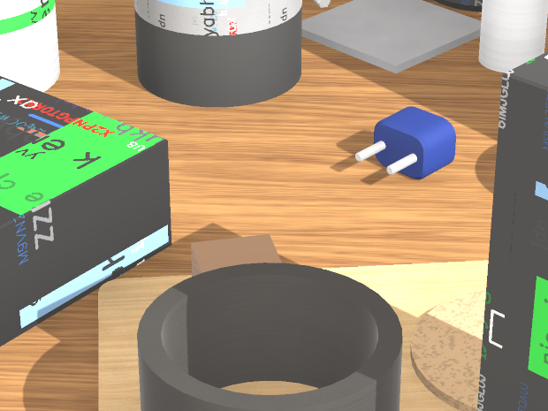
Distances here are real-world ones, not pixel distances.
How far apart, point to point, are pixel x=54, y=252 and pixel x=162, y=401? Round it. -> approx. 13cm
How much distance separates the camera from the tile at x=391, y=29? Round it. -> approx. 92cm
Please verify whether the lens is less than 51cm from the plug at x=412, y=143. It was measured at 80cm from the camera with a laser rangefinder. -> no
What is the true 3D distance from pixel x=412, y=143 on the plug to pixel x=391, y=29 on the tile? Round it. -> approx. 18cm
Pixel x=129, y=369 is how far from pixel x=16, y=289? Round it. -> approx. 6cm
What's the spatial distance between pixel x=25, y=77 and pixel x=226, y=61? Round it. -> approx. 11cm
